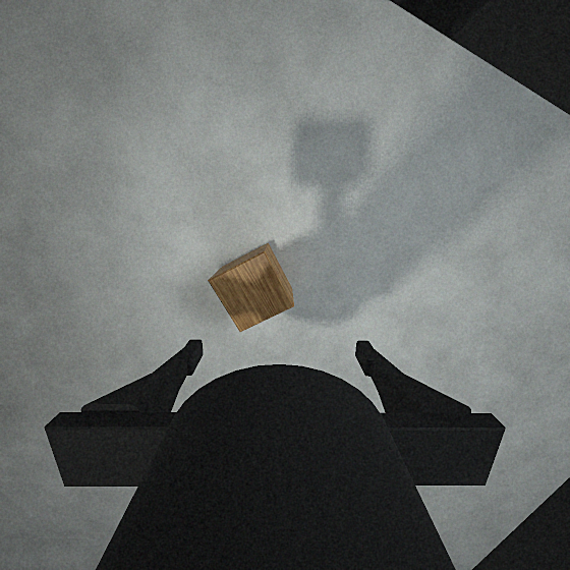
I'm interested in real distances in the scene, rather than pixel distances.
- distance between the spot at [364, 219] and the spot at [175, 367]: 191 mm
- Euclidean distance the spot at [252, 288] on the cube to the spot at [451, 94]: 216 mm
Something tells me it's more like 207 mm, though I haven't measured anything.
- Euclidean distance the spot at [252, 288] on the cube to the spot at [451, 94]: 216 mm
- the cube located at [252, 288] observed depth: 190 mm
